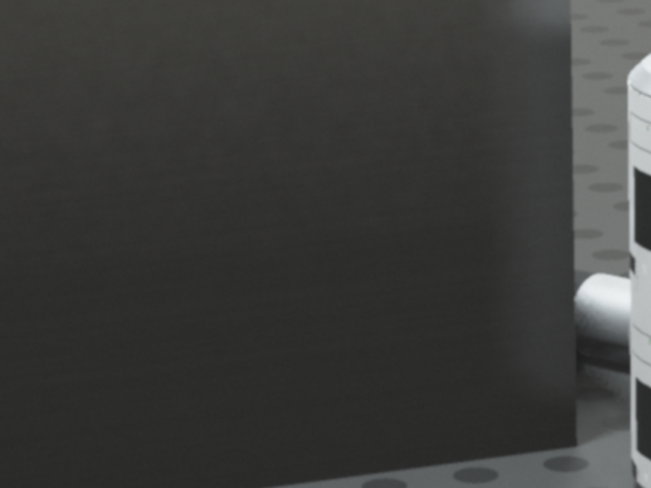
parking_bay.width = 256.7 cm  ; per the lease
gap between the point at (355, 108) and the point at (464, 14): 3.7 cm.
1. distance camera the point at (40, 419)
86.2 cm
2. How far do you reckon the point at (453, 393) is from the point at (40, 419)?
11.1 cm
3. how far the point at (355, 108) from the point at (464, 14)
3.7 cm
